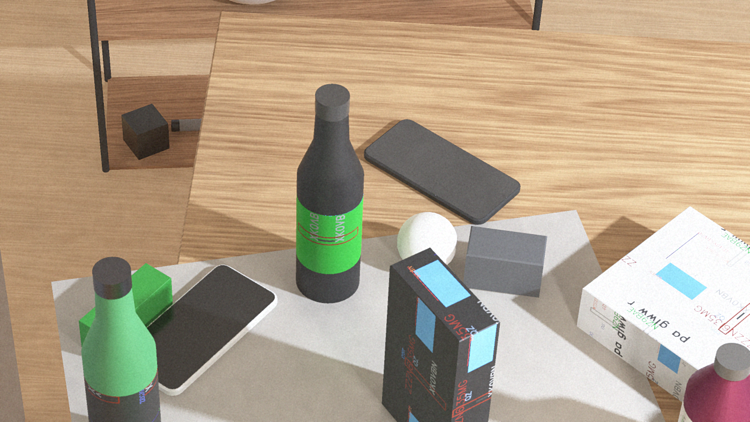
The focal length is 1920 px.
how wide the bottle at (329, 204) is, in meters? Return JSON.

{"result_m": 0.06}

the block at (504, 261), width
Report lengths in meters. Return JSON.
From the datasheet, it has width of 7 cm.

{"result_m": 0.07}

